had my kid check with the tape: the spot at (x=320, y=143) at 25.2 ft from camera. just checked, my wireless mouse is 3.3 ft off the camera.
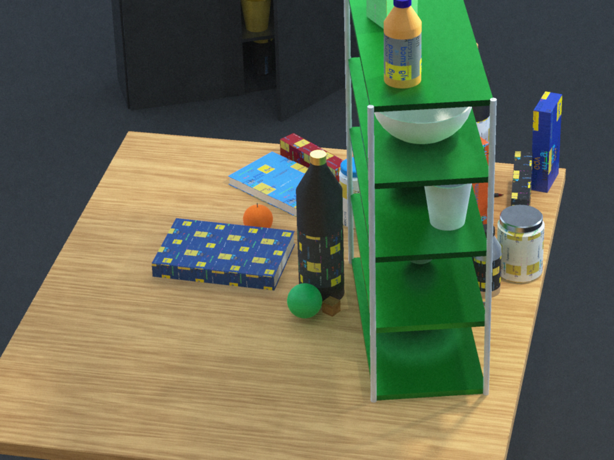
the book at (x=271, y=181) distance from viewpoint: 19.1 ft.
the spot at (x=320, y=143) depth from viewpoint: 25.2 ft.
